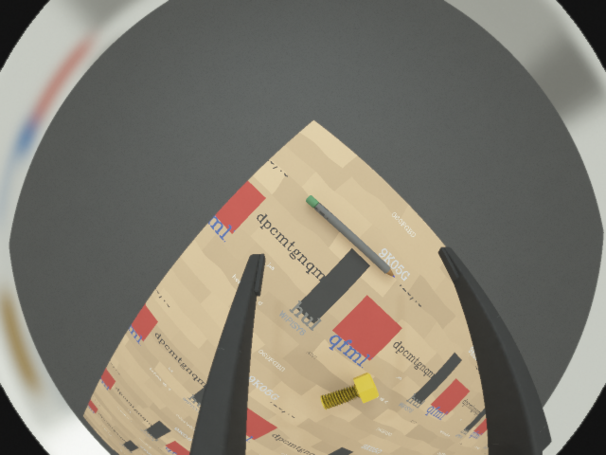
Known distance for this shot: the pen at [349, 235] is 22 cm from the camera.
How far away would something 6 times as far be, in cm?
132 cm
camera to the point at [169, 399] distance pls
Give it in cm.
20.7 cm
